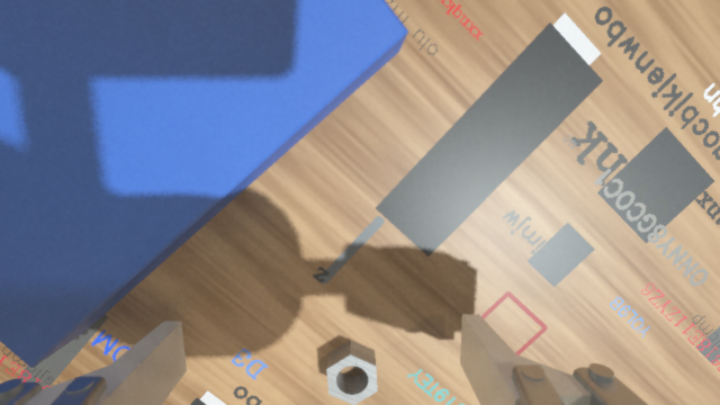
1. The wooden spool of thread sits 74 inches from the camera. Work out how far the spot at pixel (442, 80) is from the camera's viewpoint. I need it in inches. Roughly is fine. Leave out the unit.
4
